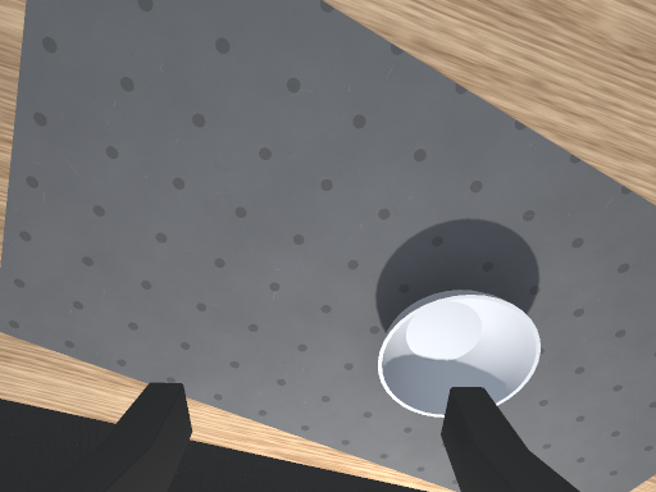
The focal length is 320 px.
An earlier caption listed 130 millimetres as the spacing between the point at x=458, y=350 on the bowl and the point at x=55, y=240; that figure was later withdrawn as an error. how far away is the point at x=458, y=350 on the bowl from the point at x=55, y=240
Around 333 millimetres, point to point.

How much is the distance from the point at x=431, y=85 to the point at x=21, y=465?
About 2773 millimetres, straight-line.

